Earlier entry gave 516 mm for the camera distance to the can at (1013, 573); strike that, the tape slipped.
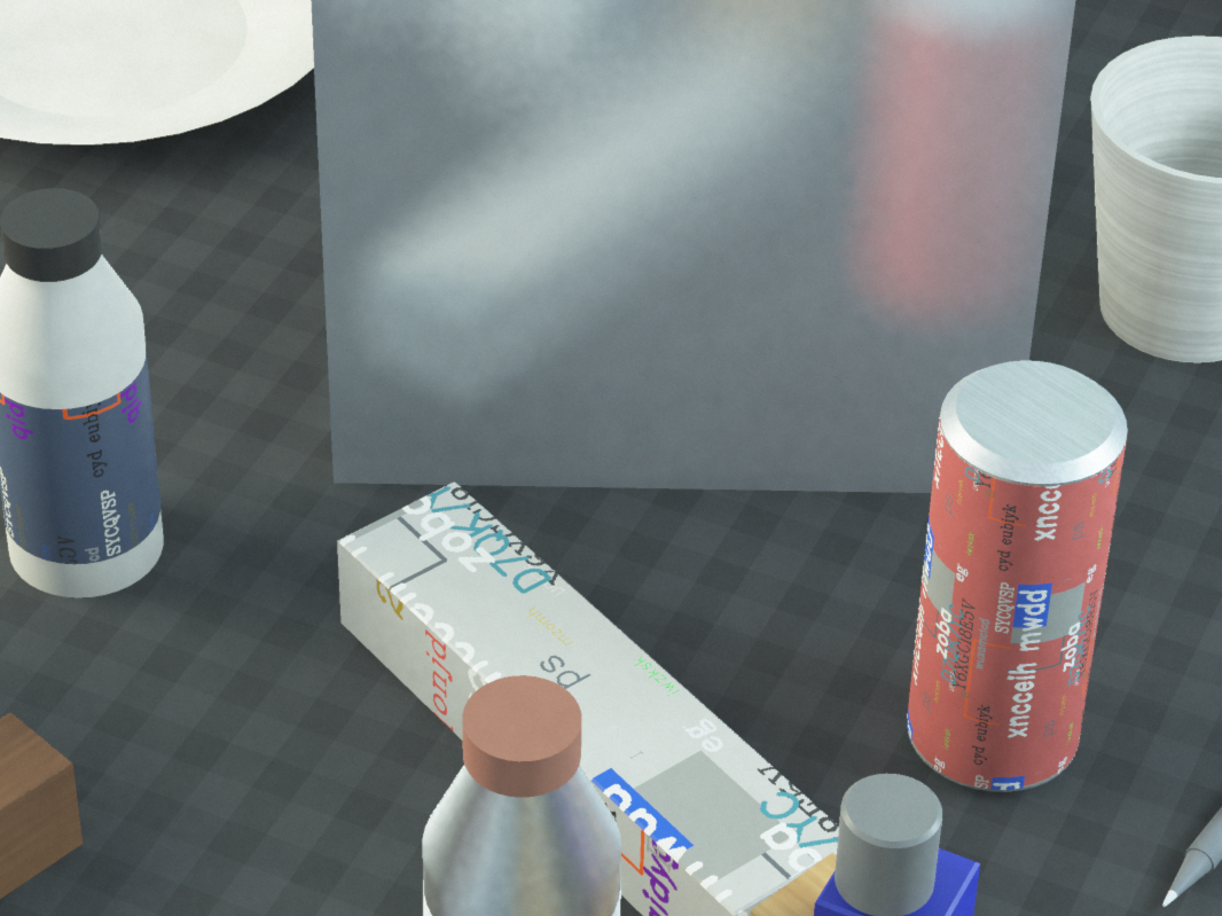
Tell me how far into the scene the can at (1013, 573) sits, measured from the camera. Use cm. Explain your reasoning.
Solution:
True span: about 5.2 cm
Endpoints: (924, 563), (1101, 588)
Apparent span = sqrt((1101 - 924)^2 + (588 - 563)^2) = 179 px
Focal length: about 3440 px
Distance from the camera = focal length * true span / apparent span = 3440 * 5.2 / 179 = 99.9 cm
